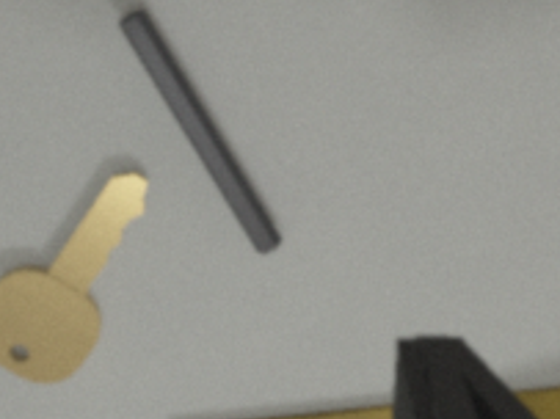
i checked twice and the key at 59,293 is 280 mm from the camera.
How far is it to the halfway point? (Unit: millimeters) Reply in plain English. That would be 140 mm.
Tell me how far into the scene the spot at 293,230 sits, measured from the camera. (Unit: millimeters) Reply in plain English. It's 277 mm away.
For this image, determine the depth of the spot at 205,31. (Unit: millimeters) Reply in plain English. 256 mm.
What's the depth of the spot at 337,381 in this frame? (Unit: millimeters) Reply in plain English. 295 mm.
